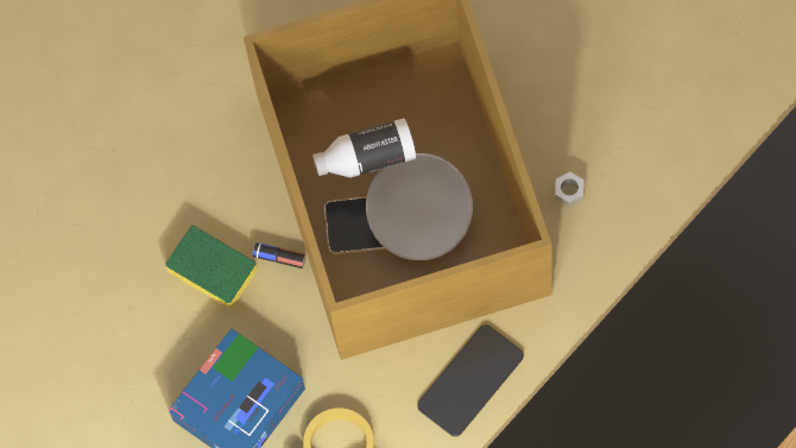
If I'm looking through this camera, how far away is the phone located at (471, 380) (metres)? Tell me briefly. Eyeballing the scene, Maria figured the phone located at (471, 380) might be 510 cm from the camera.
It's roughly 4.47 meters from the lens.

